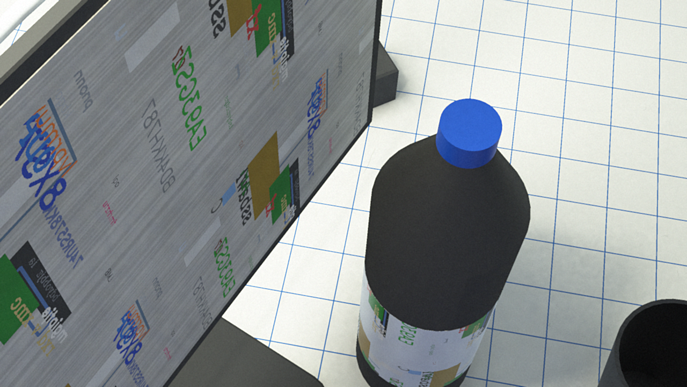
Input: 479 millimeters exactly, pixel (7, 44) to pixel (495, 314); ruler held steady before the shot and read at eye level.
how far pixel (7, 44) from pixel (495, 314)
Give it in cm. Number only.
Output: 47.9
